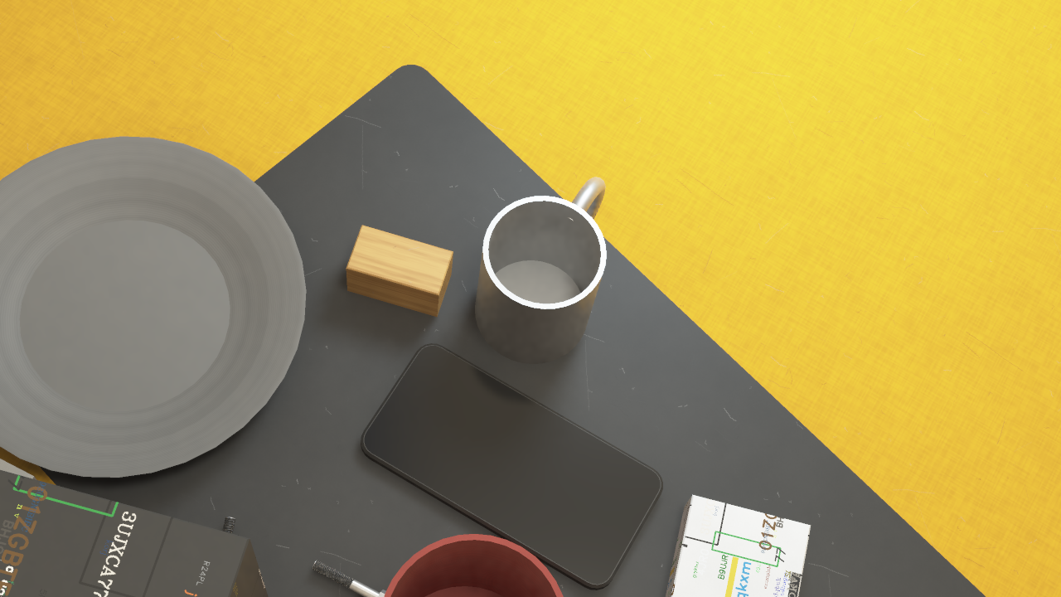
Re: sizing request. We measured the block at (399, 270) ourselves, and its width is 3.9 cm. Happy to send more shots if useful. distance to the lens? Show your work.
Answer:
Real span = 3.9 cm (your figure)
Endpoints: (389, 302), (408, 239)
Span in pixels = sqrt((408 - 389)^2 + (302 - 239)^2) = 66 px
Focal length: about 1600 px
Distance from the camera = focal length * real span / span in pixels = 1600 * 3.9 / 66 = 94.5 cm
